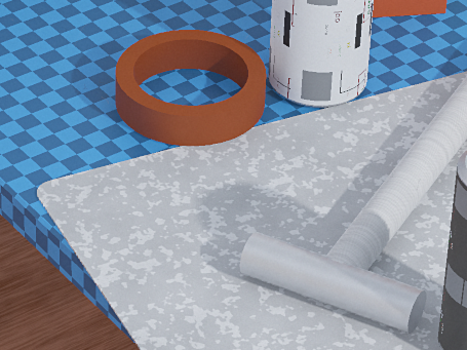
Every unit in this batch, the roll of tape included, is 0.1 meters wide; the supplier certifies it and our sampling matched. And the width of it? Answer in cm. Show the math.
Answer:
Actual span = 10.0 cm (as stated)
Answer: 10.0 cm
